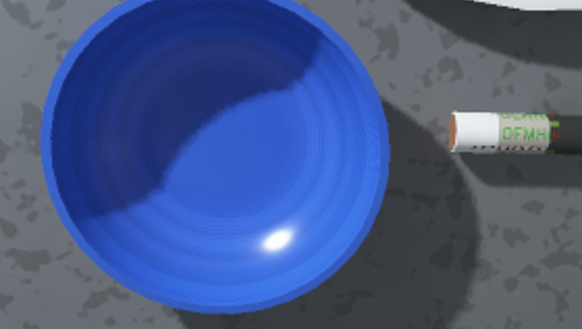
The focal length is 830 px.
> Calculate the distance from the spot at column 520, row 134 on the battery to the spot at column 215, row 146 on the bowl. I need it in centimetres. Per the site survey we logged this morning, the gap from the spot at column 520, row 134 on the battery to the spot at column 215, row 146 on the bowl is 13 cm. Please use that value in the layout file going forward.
13
